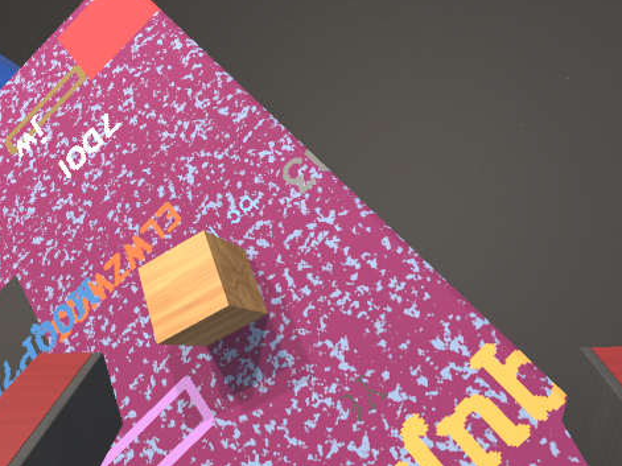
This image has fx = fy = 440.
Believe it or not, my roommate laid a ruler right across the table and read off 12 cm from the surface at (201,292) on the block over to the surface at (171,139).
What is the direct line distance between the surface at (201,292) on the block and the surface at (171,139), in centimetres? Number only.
12
